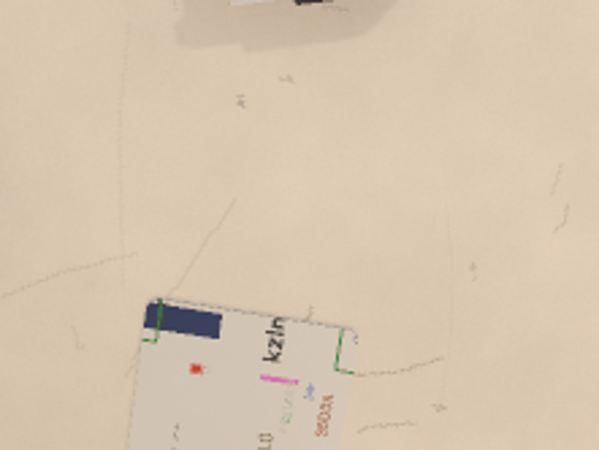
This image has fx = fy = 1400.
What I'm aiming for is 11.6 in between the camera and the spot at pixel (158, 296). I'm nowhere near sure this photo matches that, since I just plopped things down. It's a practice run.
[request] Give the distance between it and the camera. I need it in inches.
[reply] 14.3 in.
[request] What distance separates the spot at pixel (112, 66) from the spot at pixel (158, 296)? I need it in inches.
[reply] 2.3 in.
